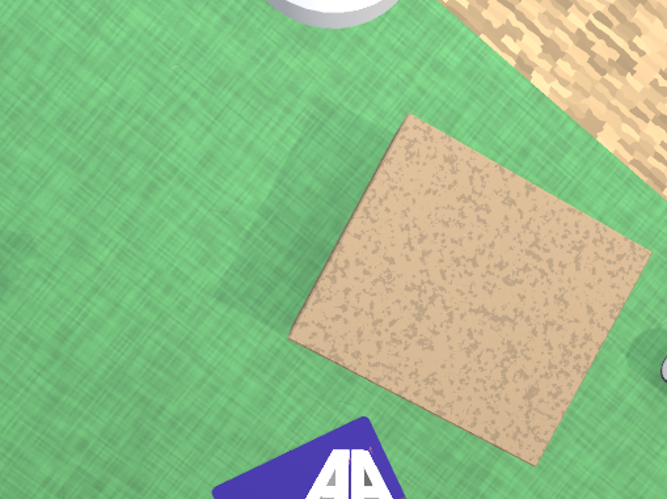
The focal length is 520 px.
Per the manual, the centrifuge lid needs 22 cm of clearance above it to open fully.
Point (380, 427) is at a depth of 25.6 cm.
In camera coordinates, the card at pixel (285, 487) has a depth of 25.4 cm.
